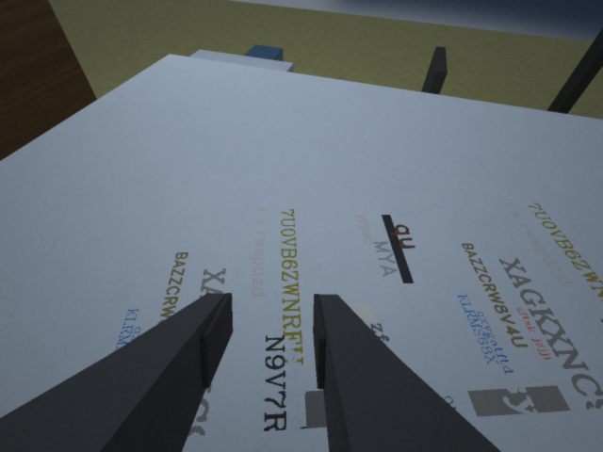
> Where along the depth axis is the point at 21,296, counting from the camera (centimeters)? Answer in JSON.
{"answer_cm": 18}
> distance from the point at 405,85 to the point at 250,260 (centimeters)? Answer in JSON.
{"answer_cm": 280}
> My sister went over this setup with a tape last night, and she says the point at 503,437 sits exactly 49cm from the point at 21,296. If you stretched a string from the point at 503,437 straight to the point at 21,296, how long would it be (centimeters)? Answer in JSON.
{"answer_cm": 49}
